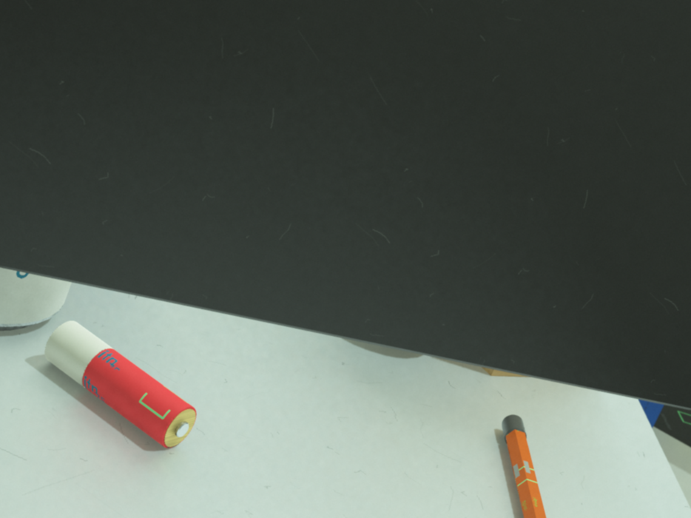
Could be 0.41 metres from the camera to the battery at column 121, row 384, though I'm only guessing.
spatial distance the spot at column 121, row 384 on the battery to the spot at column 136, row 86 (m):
0.157
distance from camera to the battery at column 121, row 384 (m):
0.548
